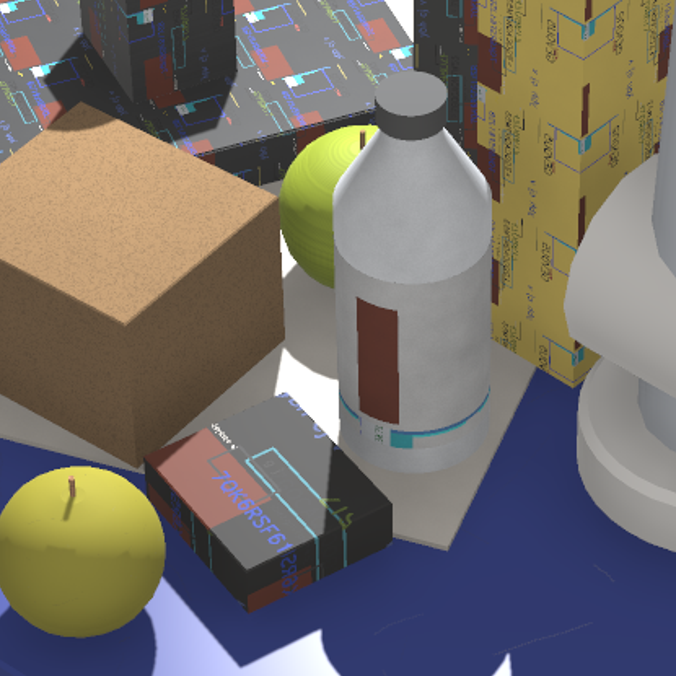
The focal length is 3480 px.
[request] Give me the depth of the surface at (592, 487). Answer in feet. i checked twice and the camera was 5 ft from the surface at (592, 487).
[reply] According to the information above, 5 ft.
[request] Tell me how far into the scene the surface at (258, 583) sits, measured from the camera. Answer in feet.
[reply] The camera is 4.8 ft from the surface at (258, 583).
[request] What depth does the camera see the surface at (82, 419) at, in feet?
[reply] The depth is 5.1 ft.
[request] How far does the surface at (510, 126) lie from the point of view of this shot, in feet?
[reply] The depth is 5 ft.
